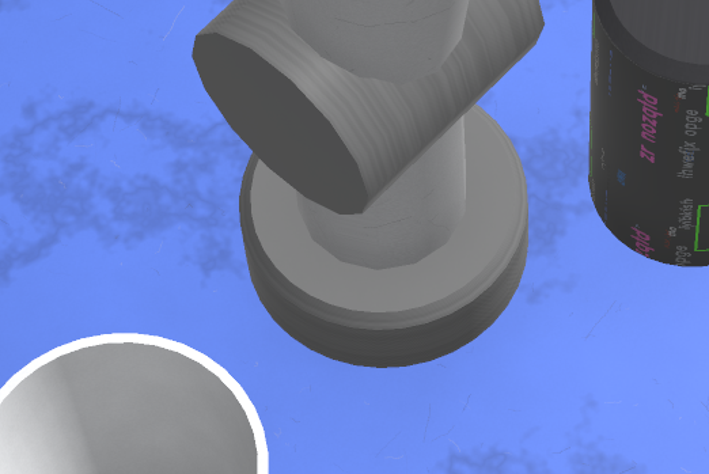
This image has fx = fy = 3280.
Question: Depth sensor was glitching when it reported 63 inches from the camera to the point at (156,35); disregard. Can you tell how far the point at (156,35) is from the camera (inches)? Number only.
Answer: 43.4

